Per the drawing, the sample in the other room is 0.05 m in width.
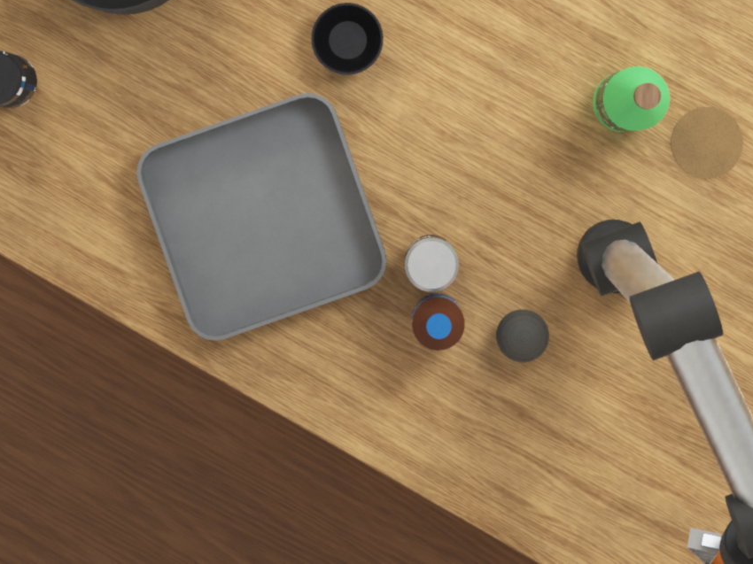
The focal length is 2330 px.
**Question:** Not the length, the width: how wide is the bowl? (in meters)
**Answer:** 0.09 m.

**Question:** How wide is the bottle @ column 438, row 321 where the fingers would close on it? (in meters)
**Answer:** 0.06 m.

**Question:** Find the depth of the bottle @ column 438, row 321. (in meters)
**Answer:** 2.82 m.

